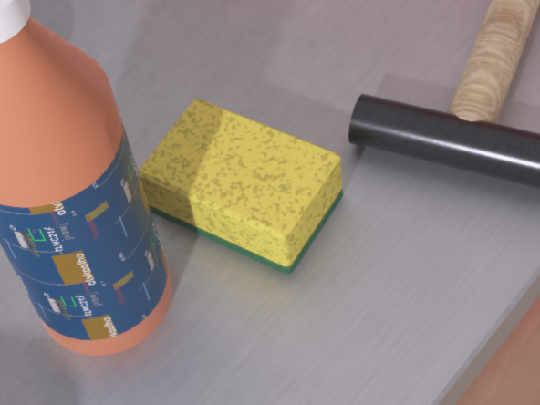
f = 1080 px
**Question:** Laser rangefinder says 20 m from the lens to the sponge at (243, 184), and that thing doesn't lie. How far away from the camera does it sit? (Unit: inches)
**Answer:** I think there's been a mix-up: it looks like 20.4 inches, not 20 m.

